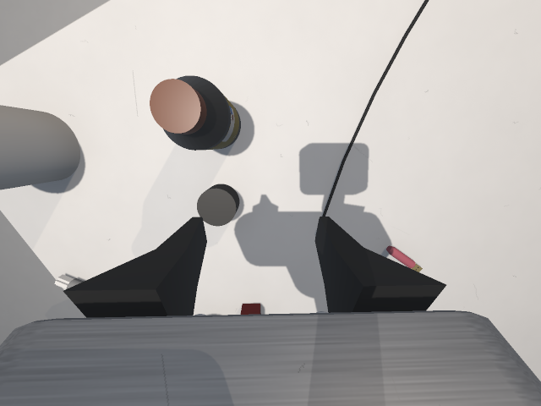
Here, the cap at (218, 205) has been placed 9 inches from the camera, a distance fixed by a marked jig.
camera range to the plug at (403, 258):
10 inches
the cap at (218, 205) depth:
9 inches
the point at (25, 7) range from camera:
34 inches
